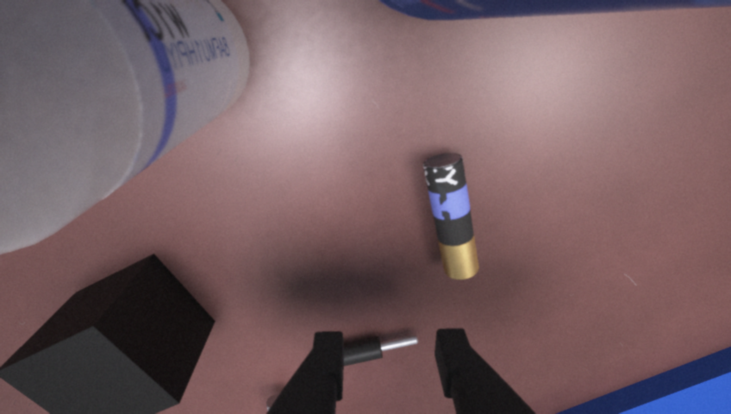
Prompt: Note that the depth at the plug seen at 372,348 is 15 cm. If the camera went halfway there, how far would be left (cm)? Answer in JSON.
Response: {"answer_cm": 7.5}

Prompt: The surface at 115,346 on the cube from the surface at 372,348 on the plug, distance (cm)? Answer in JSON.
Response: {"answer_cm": 8.8}

